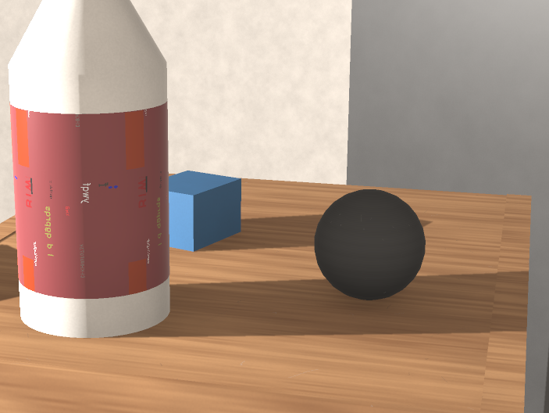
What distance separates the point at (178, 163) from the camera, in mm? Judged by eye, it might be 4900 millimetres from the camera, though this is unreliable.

3882

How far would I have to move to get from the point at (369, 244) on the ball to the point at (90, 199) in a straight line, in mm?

107

